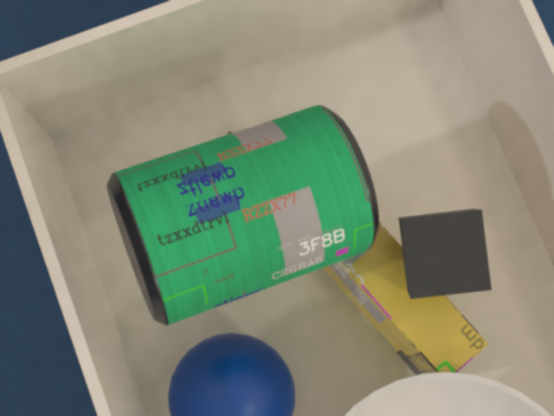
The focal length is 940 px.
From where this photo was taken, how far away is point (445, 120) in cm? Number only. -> 56.6
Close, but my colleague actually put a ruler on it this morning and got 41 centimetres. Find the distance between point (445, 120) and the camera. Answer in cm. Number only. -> 41
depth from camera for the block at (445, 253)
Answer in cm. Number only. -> 31.4
